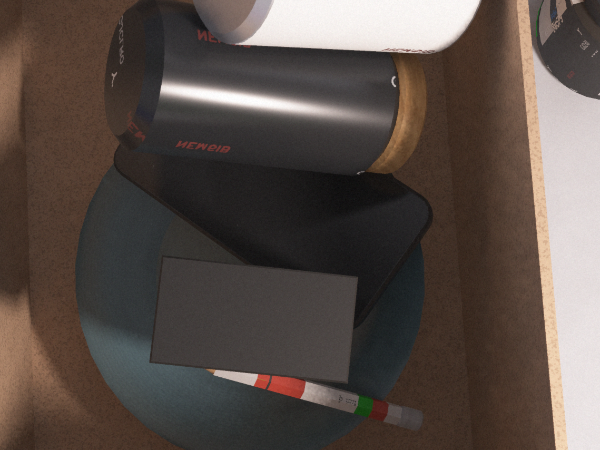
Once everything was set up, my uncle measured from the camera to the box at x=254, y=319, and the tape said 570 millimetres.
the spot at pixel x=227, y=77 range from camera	577 millimetres
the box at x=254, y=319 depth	570 millimetres
